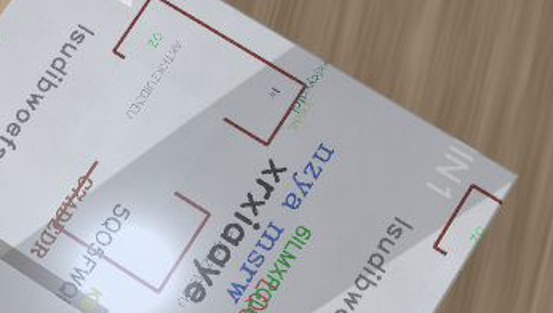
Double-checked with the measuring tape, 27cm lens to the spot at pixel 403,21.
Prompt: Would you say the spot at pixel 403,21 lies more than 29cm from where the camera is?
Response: no

